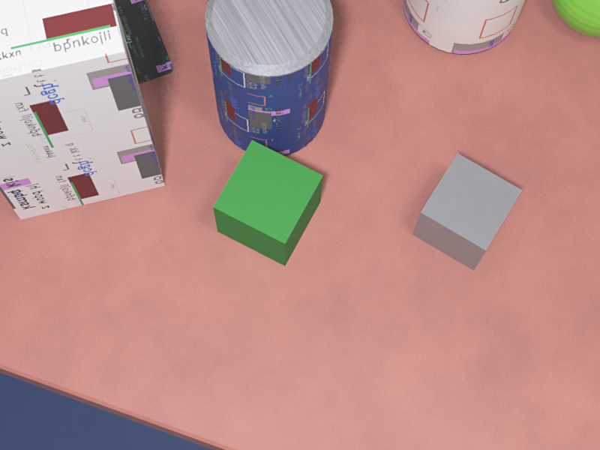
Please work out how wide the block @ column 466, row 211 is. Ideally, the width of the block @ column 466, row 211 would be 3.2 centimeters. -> 4.2 centimeters
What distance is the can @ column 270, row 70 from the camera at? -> 56.9 centimeters
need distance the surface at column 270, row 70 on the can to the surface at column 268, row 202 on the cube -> 8.7 centimeters
